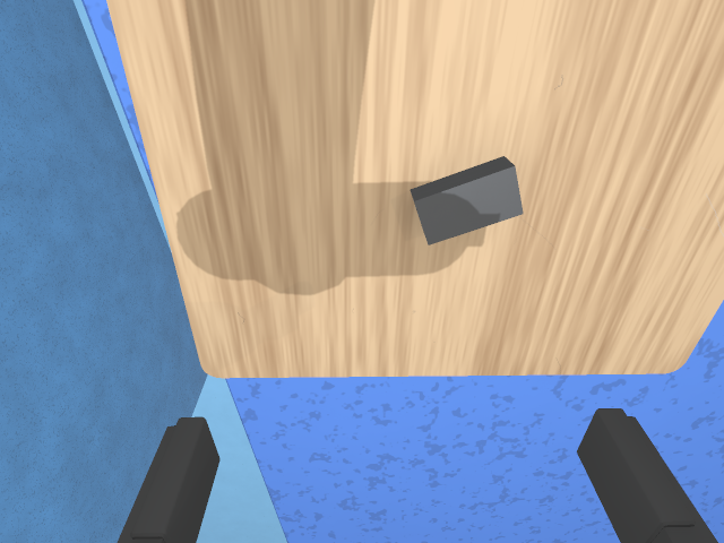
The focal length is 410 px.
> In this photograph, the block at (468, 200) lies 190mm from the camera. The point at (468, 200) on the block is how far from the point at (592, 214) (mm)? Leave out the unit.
73
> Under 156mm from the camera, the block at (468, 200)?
no
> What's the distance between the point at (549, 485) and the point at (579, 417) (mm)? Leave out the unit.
87
